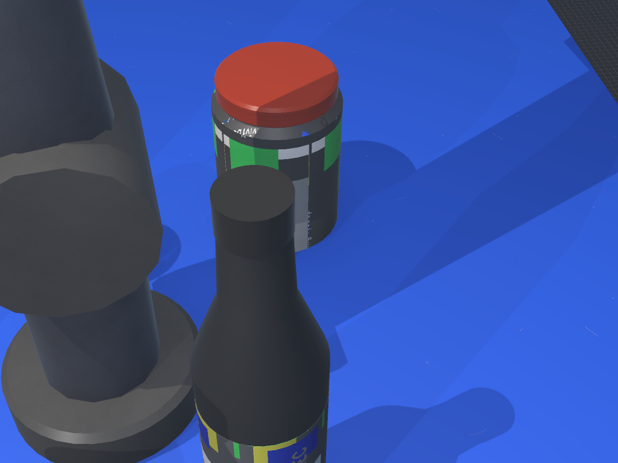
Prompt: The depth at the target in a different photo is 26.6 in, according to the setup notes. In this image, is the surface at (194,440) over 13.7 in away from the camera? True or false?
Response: True

